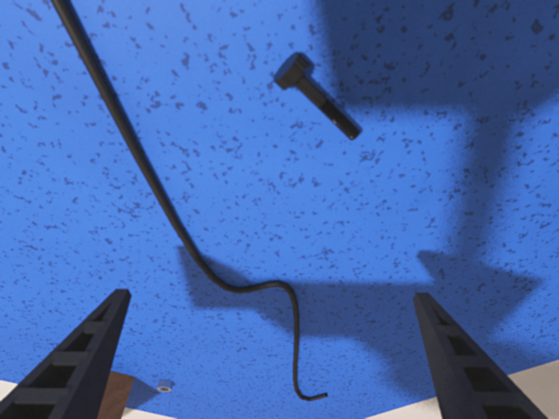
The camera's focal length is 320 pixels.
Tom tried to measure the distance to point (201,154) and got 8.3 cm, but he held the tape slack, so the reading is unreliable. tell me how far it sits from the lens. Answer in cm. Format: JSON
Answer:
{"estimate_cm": 10.9}
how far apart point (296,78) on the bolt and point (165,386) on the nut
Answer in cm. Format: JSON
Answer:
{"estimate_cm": 24.2}
